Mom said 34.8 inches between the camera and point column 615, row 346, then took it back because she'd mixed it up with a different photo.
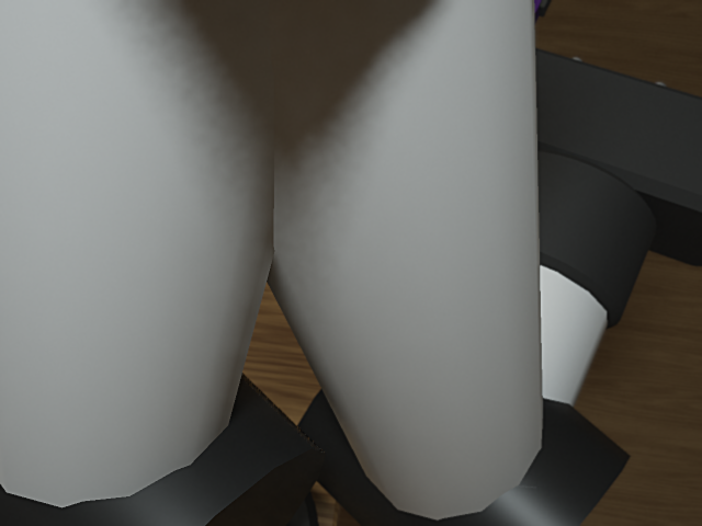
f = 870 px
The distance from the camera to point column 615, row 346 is 50.9 inches.
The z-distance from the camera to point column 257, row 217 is 5.6 inches.
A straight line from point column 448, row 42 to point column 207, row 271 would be 2.1 inches long.
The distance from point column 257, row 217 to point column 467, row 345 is 2.6 inches.
